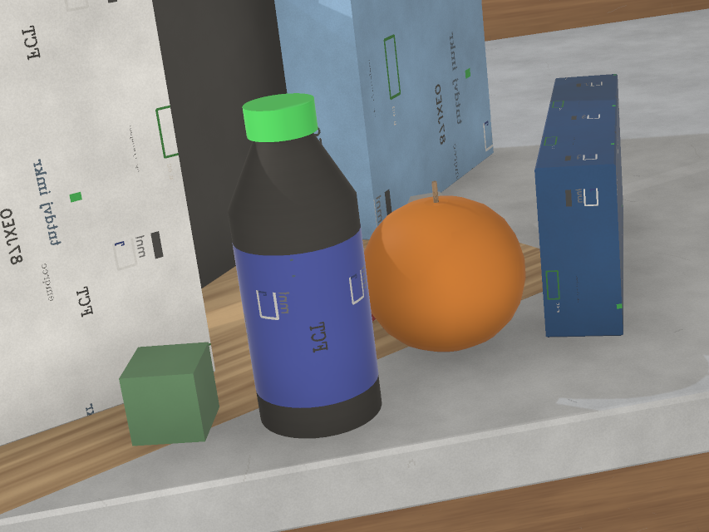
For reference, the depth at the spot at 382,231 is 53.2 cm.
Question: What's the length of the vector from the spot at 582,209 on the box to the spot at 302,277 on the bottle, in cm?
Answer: 13.6 centimeters

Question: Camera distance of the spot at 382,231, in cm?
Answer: 53.2 centimeters

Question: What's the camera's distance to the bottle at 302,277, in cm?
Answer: 46.2 centimeters

